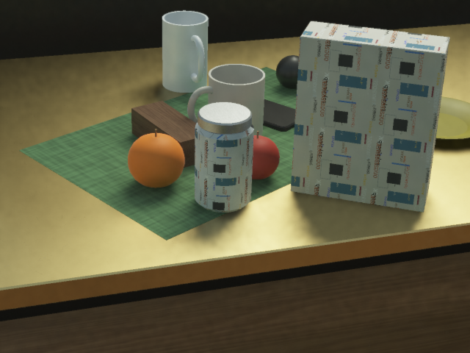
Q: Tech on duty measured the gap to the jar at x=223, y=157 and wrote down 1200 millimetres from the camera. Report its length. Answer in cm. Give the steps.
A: Depth ≈ 120.0 cm (your figure)
Edge pixels: (221, 212), (225, 102)
Size in the image = √((225 − 221)² + (212 − 102)²) = 110 px
Focal length ≈ 960 px
Actual size = depth × size in the image / focal length = 120.0 × 110 / 960 = 13.8 cm
